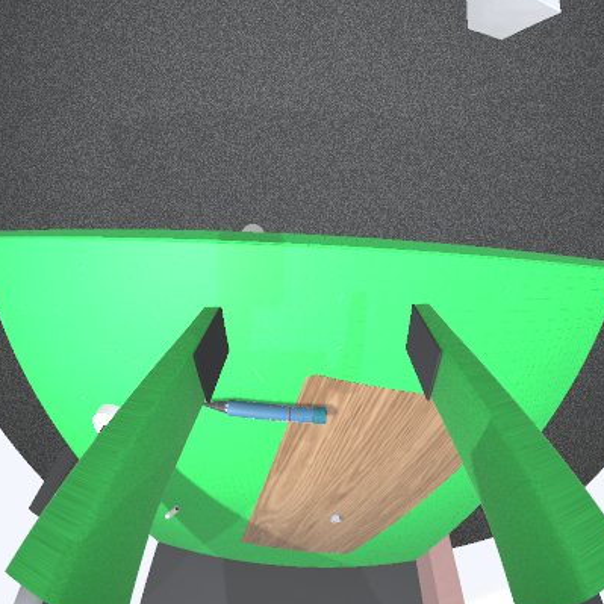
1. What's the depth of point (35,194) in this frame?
1.073 m.
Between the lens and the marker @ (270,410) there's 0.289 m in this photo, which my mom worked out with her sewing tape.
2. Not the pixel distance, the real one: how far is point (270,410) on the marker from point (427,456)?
0.229 m.
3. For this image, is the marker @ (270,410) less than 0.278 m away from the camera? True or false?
False.
